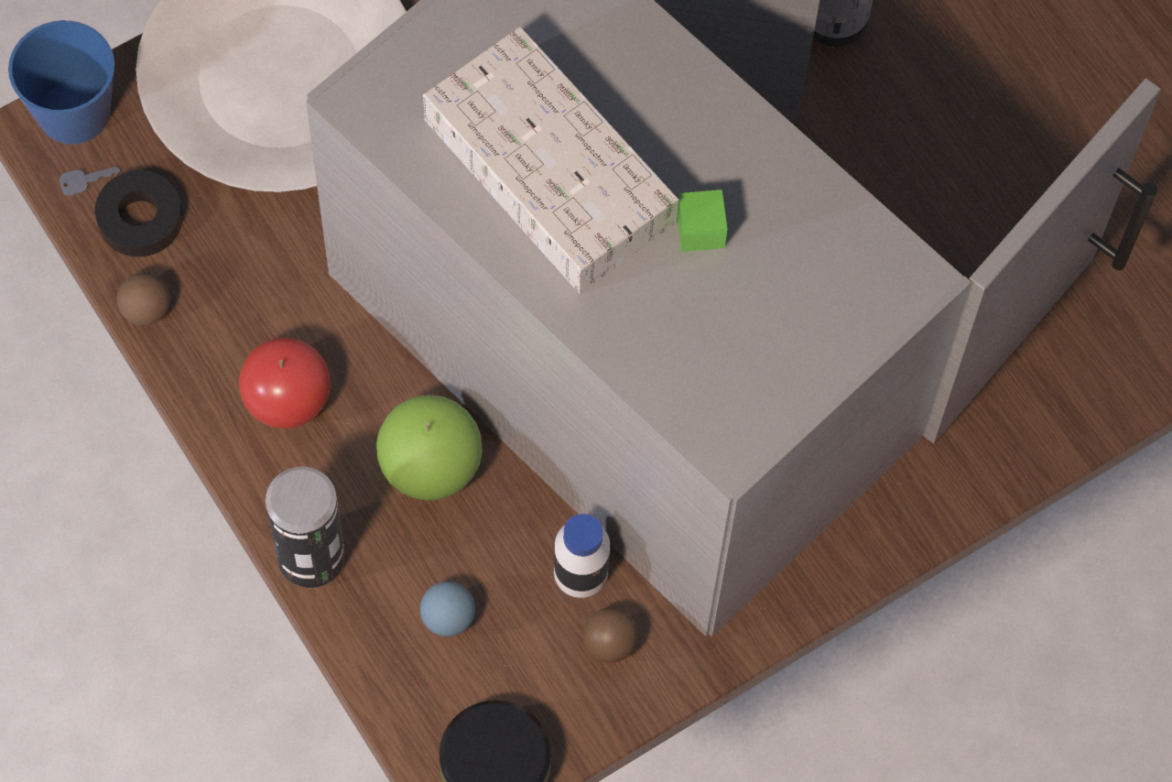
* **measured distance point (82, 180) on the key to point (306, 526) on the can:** 0.43 metres.
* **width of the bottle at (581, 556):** 0.04 metres.
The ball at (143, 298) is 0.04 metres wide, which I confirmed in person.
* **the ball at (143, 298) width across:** 0.04 metres.
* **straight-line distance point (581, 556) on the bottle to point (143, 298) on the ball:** 0.4 metres.
